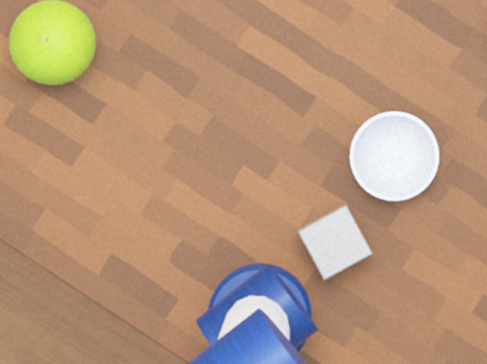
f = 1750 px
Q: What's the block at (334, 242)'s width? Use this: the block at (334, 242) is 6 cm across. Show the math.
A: Real span ≈ 6.0 cm (your figure)
There's nothing to calculate: the width is 6.0 cm.
